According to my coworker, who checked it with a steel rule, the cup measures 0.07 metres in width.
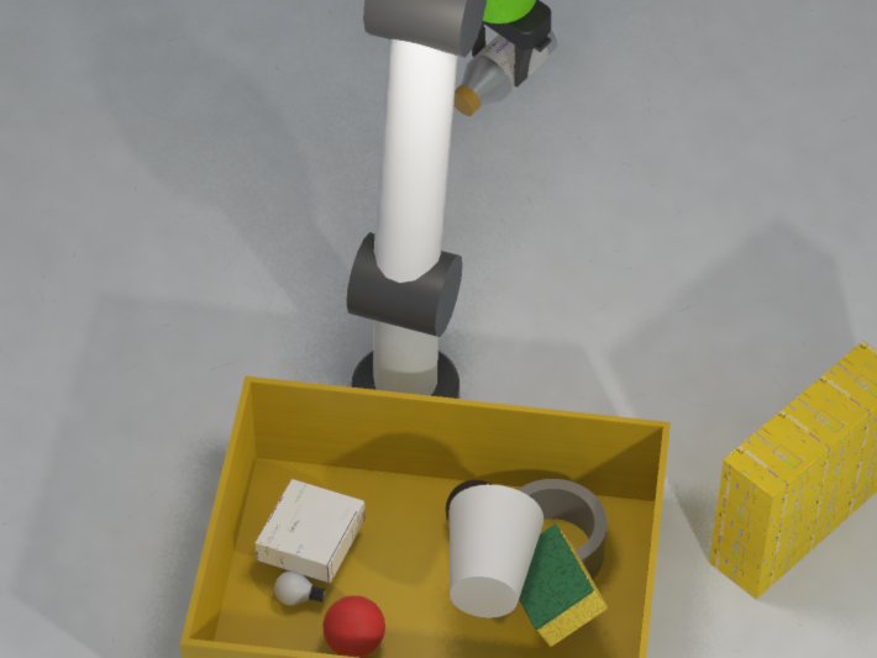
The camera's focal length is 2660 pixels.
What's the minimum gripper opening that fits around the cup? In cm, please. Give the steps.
True size = 7.0 cm, as given
No estimate is needed, so the answer is 7.0 cm.
